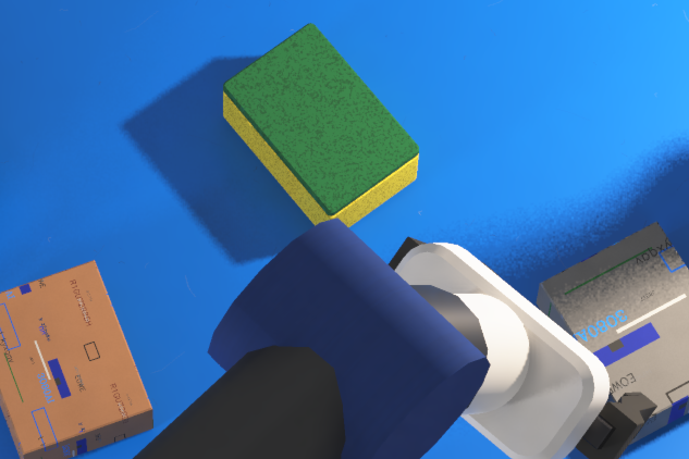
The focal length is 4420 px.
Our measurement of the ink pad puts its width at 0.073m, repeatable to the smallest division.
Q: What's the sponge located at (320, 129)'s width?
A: 0.07m
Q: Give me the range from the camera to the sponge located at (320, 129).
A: 2.26m
